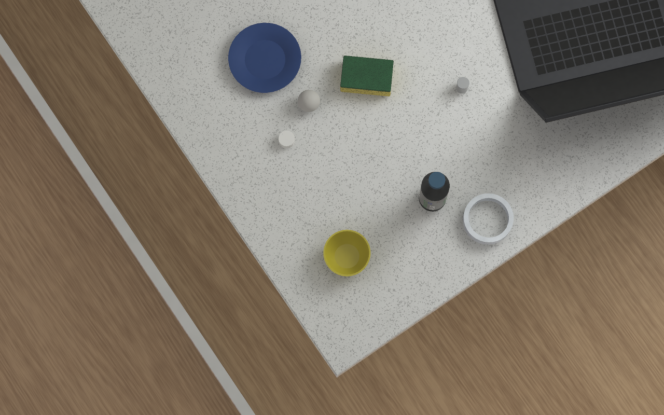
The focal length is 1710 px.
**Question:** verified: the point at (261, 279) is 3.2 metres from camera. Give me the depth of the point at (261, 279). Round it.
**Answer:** It's 3.2 metres away.

